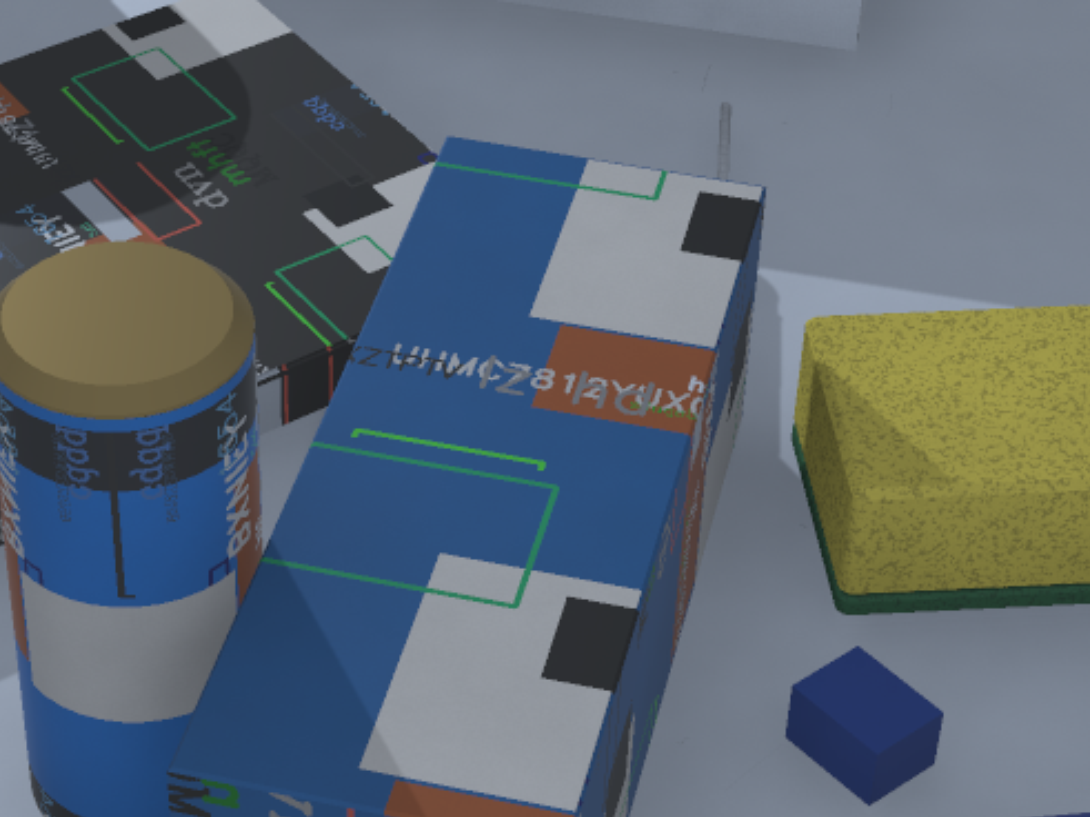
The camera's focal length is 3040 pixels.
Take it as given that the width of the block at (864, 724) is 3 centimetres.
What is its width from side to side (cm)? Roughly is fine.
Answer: 3 centimetres
